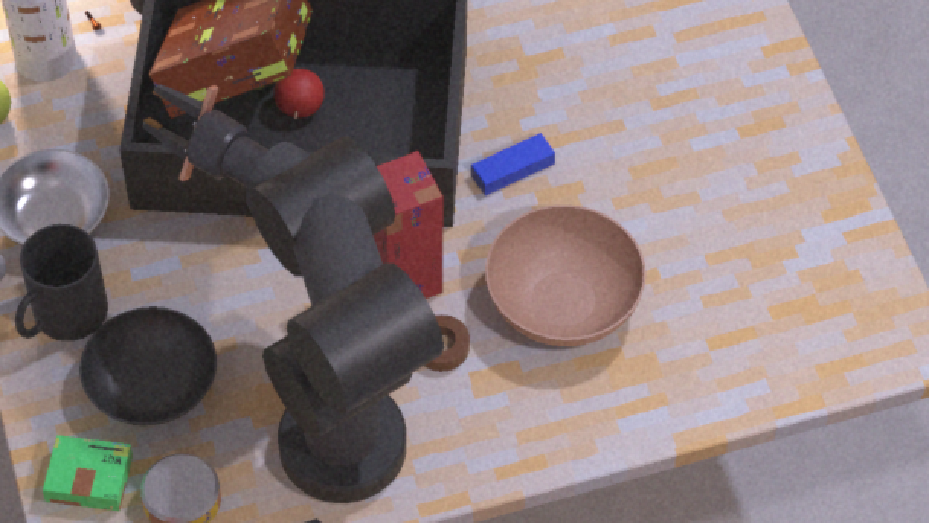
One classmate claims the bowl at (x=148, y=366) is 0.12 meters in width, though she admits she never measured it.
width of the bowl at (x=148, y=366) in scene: 0.15 meters
